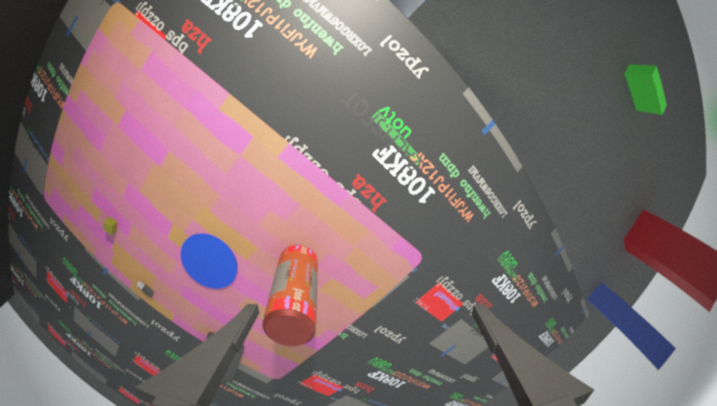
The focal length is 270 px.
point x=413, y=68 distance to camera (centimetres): 29.4
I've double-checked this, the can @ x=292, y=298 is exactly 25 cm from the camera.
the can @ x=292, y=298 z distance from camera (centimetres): 25
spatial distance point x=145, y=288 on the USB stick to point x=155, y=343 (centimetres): 16.8
